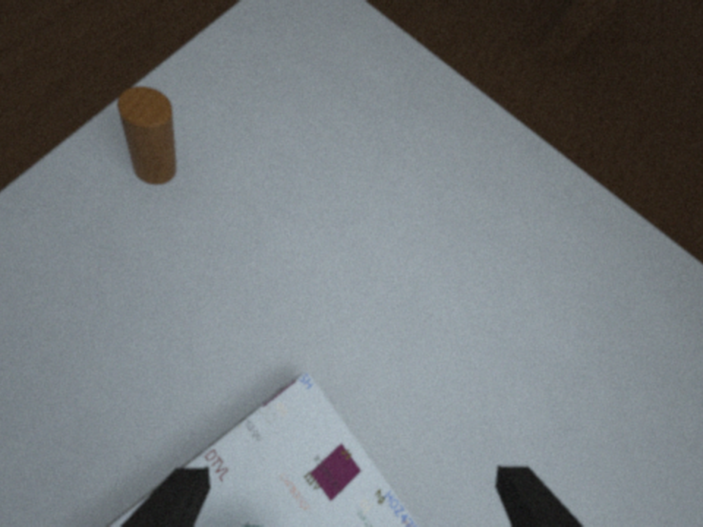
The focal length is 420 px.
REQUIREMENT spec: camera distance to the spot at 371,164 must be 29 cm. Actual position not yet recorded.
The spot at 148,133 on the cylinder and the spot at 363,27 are 29.3 cm apart.
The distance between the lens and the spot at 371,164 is 39.4 cm.
